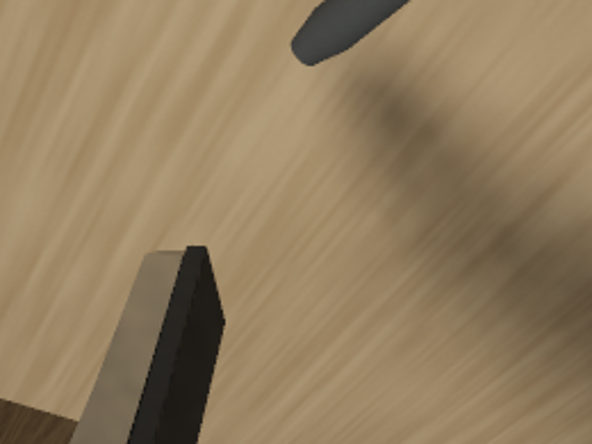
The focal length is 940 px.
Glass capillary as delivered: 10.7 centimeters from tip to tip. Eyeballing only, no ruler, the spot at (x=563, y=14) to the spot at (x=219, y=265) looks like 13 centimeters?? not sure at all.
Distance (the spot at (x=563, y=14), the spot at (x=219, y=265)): 9.5 centimeters
